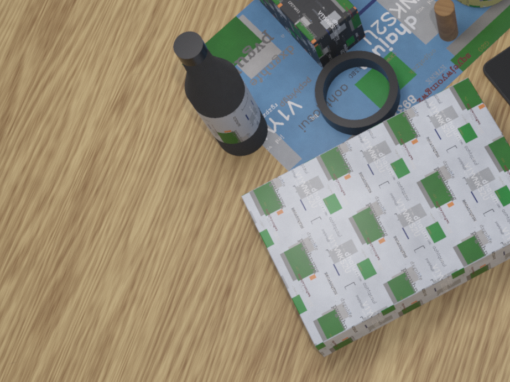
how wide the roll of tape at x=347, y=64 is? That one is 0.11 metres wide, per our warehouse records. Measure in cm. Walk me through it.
Real size = 11.0 cm (your figure)
Answer: 11.0 cm
